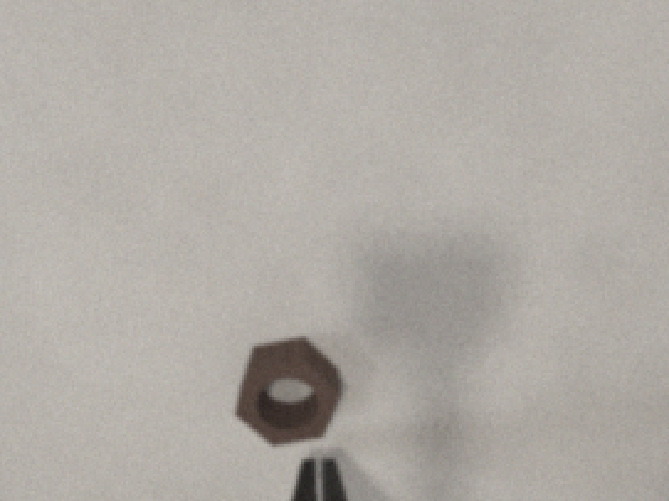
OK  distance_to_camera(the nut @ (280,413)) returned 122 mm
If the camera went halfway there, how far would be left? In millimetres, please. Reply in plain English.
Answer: That would be 61 mm.
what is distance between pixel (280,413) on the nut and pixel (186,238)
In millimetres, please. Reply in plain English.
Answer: It comes to 41 mm.
